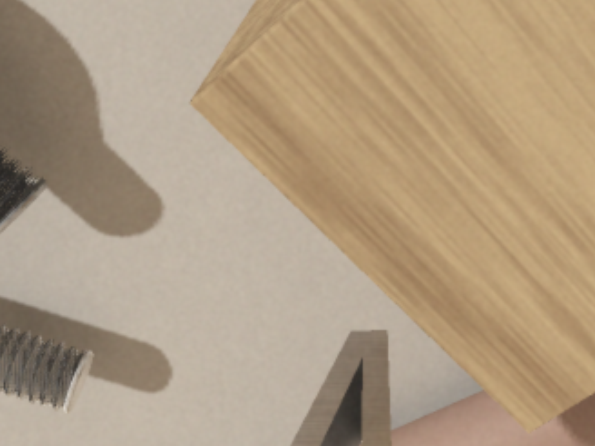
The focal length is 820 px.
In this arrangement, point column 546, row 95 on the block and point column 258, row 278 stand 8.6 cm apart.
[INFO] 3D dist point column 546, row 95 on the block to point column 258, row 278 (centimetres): 8.6
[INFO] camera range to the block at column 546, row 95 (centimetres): 7.4
